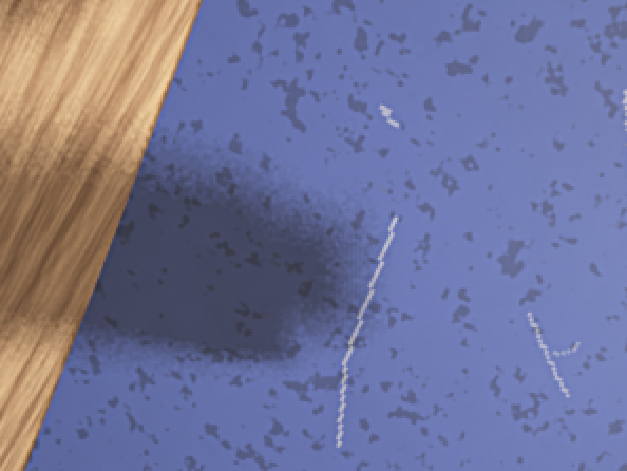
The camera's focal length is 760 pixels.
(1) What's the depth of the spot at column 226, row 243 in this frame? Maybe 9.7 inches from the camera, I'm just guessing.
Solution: 6.3 inches
